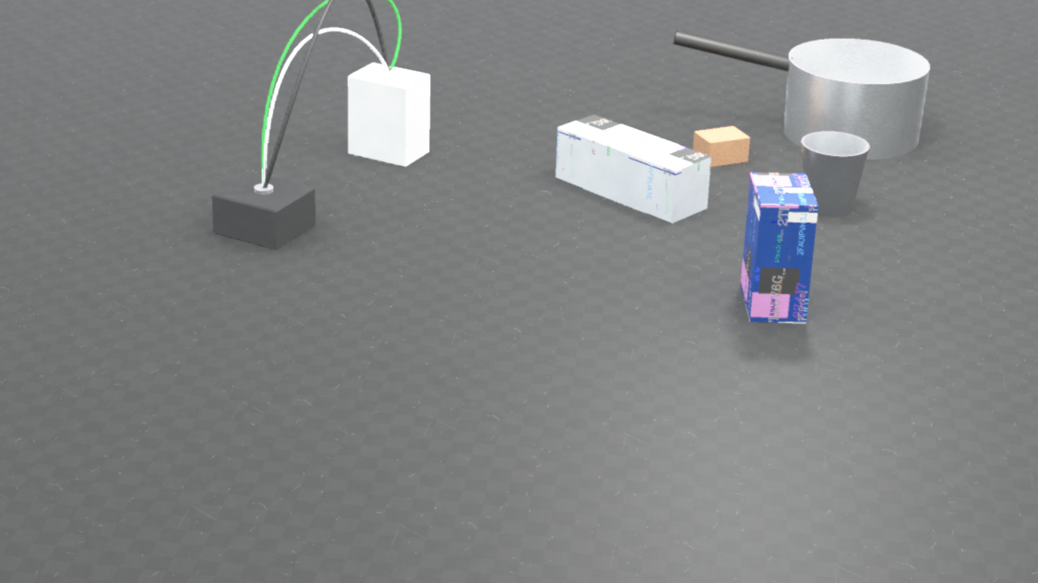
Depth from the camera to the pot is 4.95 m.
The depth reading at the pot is 4.95 m.
